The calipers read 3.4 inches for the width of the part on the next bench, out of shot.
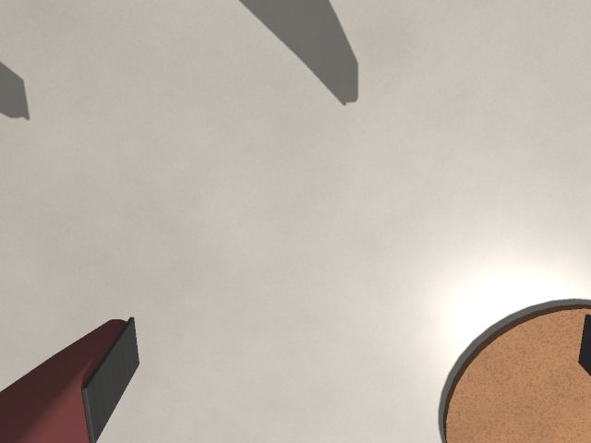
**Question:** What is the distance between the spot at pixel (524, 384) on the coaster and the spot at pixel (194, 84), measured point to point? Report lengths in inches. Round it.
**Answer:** 6 inches

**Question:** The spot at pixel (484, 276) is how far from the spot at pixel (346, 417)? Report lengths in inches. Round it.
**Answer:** 3 inches

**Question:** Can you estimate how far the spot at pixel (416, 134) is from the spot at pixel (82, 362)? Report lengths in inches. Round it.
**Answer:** 5 inches

